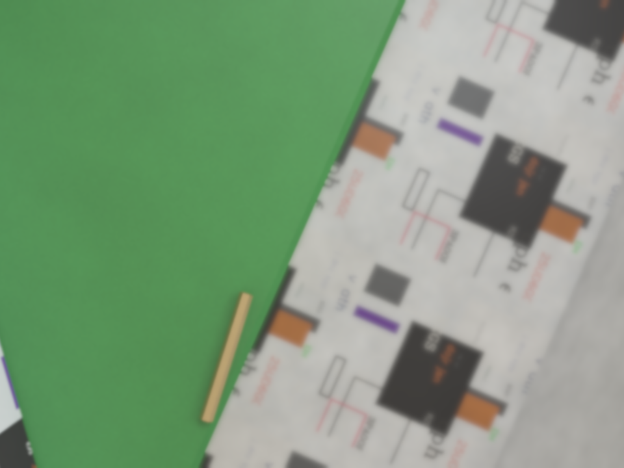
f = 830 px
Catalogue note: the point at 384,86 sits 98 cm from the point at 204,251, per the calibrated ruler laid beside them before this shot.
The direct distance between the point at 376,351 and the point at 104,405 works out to 96.6 cm.
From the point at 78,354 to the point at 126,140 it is 7.6 cm.
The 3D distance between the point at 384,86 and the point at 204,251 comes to 98 cm.
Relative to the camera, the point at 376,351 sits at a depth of 123.2 cm.
